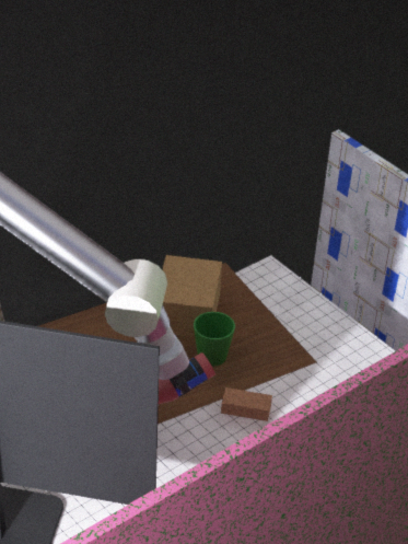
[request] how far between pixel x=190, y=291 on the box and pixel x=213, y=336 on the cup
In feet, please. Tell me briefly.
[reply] Between pixel x=190, y=291 on the box and pixel x=213, y=336 on the cup, the distance is 0.3 ft.
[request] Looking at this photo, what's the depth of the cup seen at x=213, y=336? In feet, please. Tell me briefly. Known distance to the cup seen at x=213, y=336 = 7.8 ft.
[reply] The cup seen at x=213, y=336 has a depth from the camera of 7.8 ft.
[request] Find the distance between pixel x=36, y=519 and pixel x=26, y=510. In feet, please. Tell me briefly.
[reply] The direct distance between pixel x=36, y=519 and pixel x=26, y=510 works out to 0.1 ft.
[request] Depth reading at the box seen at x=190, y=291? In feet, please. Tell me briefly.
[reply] Seen from the camera, the box seen at x=190, y=291 lies at a depth of 7.8 ft.
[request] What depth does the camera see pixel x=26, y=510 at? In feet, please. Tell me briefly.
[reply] Seen from the camera, pixel x=26, y=510 lies at a depth of 6.7 ft.
